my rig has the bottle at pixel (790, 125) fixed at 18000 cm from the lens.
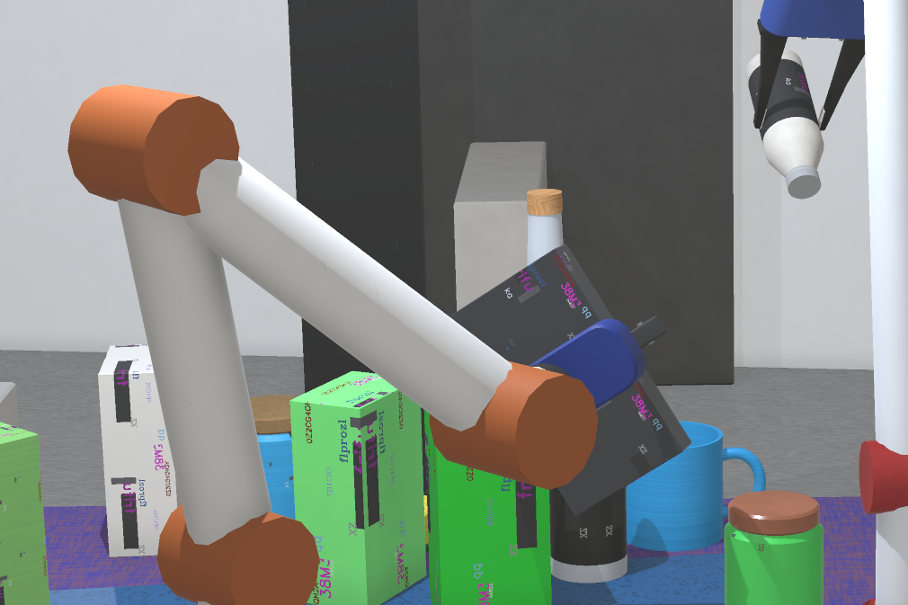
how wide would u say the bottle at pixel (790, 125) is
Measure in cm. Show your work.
18000 cm can't be right, so I'll go by the picture.
Depth ≈ 241.9 cm
Edges: (759, 133), (817, 117)
Span in the image = √((817 − 759)² + (133 − 117)²) = 60 px
Focal length ≈ 2670 px
Real span = depth × span in the image / focal length = 241.9 × 60 / 2670 = 5.4 cm
